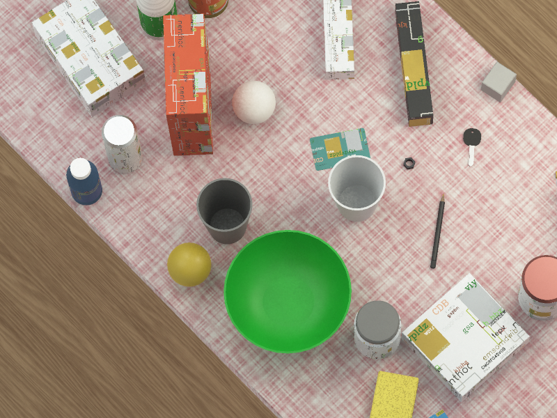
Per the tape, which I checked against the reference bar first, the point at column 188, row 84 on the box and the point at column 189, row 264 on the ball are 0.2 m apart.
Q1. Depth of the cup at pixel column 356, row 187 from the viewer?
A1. ~3.43 m

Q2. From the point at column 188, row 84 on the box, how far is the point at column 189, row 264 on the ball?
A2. 0.2 m

